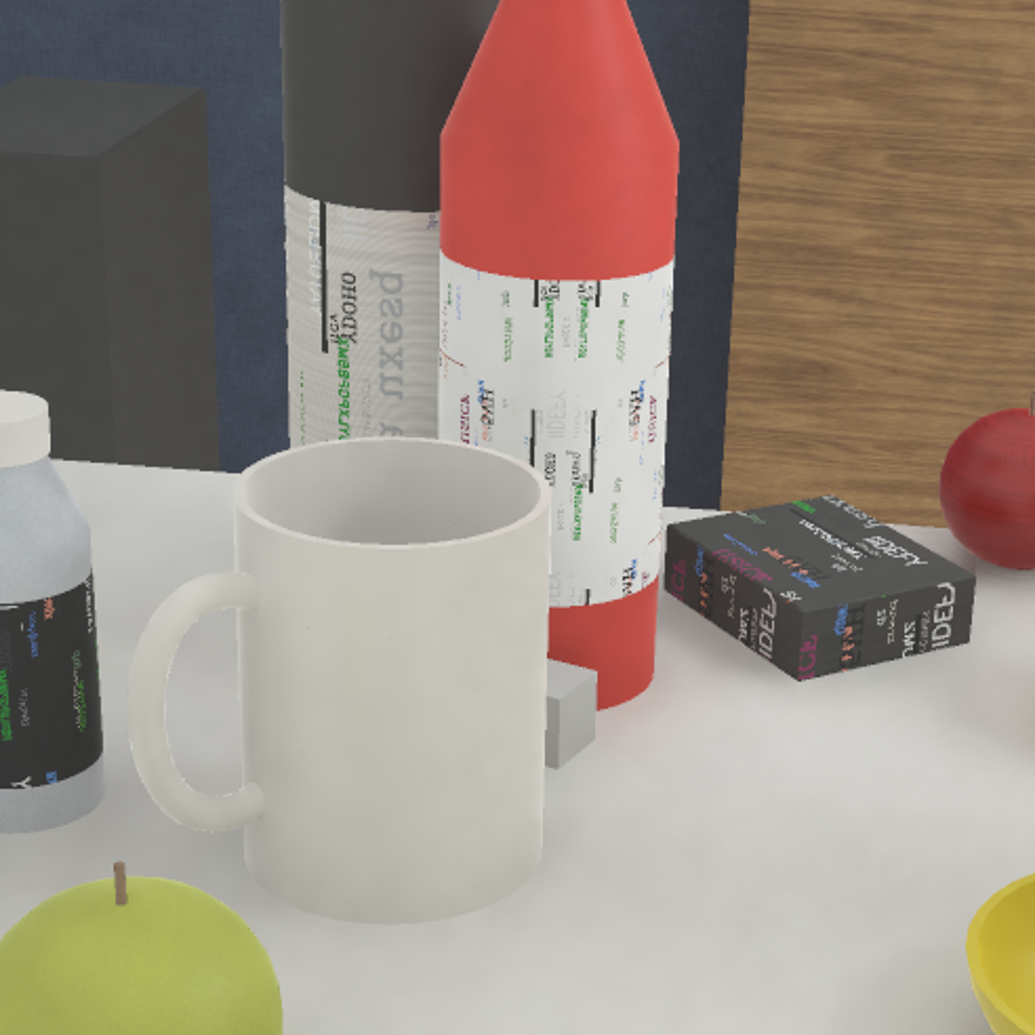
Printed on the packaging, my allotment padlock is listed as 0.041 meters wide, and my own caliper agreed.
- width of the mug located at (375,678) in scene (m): 0.11
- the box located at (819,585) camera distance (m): 0.81
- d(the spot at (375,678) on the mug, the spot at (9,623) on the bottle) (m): 0.12
